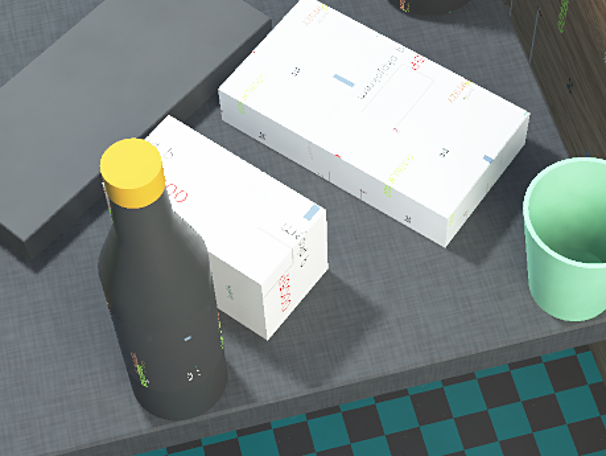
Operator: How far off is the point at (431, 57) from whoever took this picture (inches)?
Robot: 40.7 inches
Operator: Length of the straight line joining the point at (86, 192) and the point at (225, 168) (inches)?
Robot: 4.4 inches
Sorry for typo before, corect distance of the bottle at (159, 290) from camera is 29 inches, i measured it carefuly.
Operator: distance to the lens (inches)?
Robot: 29 inches
